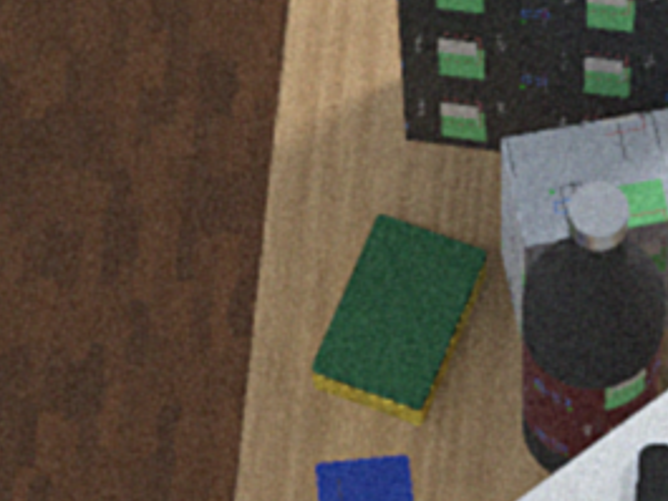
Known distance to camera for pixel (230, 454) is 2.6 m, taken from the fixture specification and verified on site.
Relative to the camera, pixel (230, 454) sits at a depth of 2.6 m.
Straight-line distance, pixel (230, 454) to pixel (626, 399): 0.93 m.
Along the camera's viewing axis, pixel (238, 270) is 2.66 m out.
